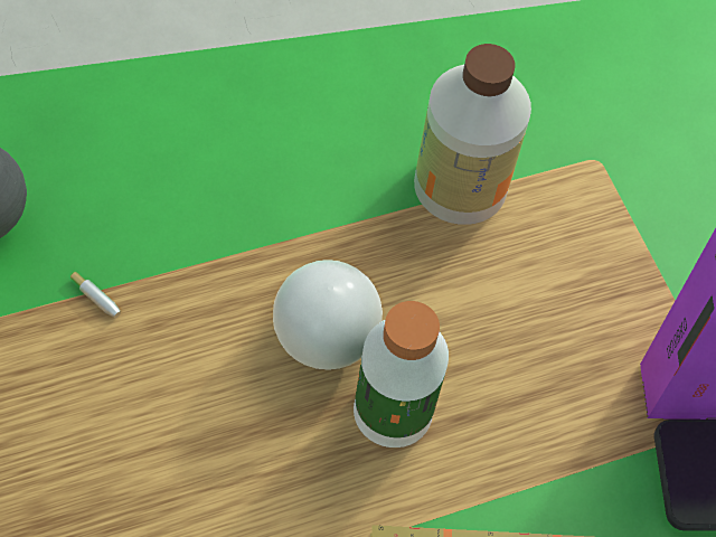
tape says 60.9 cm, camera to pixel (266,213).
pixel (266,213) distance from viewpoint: 60.9 cm
